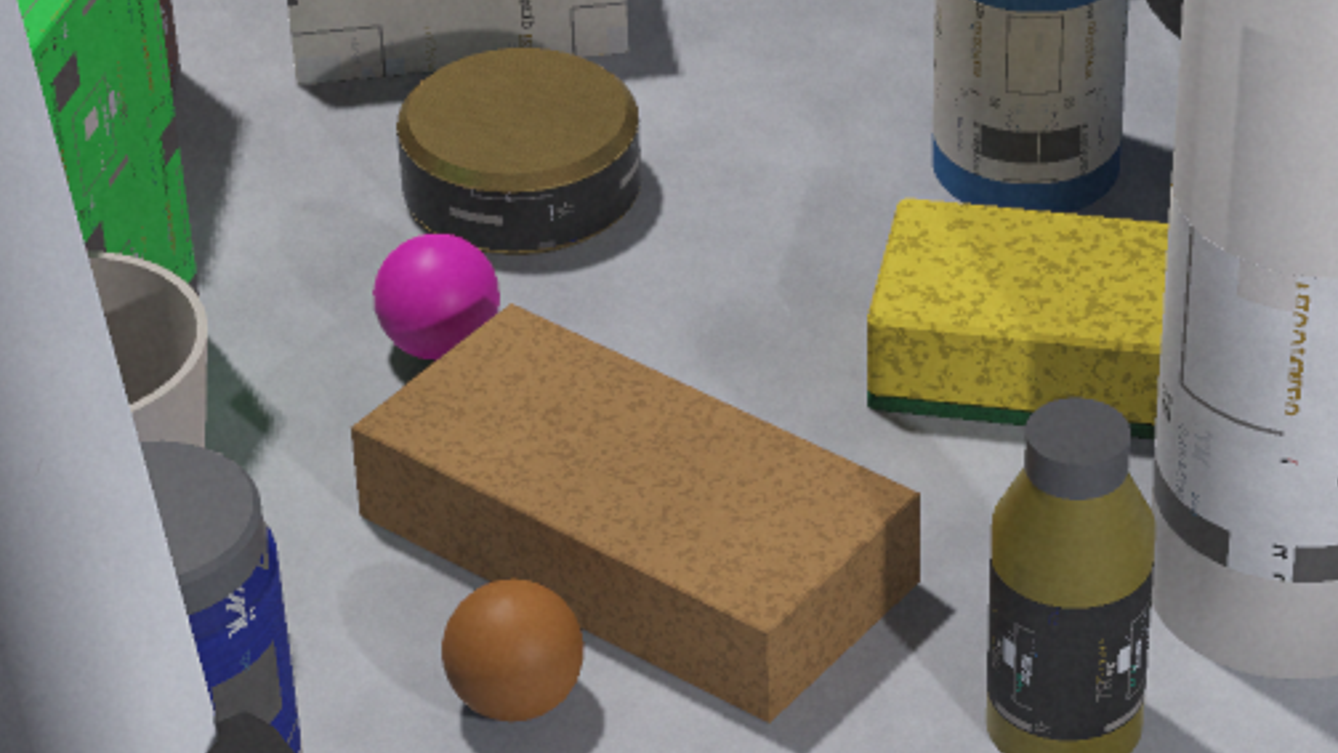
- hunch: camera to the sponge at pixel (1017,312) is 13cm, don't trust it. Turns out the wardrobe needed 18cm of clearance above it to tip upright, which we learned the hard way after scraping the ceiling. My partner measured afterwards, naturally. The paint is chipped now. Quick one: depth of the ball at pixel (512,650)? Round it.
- About 116cm.
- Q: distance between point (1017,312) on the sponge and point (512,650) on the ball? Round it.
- About 22cm.
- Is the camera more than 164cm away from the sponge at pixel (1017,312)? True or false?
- False
